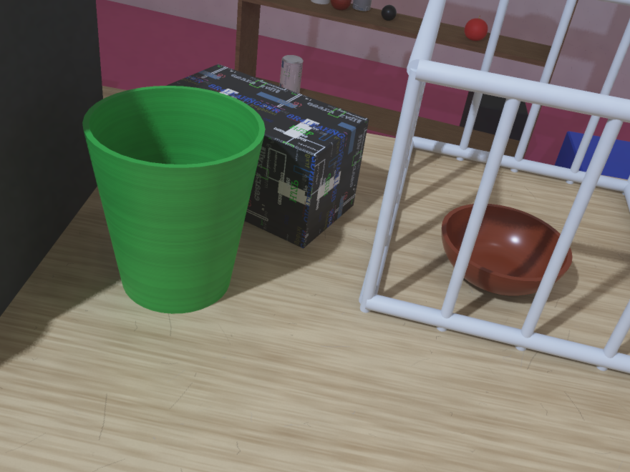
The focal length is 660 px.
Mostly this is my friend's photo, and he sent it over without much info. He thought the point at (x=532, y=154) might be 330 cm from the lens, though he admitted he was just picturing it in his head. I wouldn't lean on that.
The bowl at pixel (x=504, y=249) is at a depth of 45 cm.
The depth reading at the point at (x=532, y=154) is 268.5 cm.
